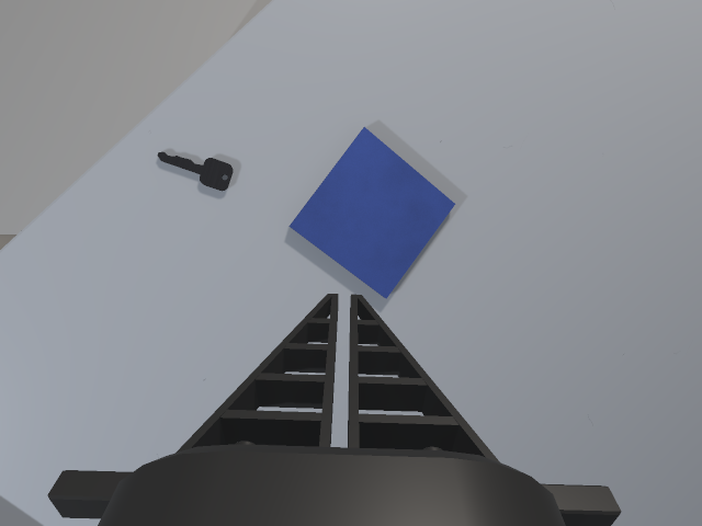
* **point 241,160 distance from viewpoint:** 28.1 centimeters.
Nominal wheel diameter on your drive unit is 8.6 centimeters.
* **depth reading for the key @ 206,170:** 27.4 centimeters.
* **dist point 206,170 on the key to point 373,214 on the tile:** 11.9 centimeters.
